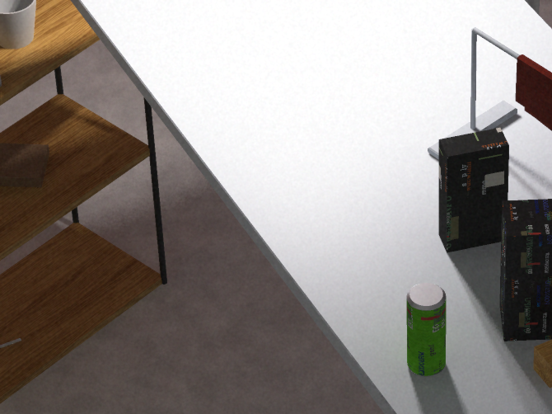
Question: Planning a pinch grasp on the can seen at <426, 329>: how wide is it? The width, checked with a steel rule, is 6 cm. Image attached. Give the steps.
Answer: Physical span ≈ 6.0 cm (given)
So the width is 6.0 cm.
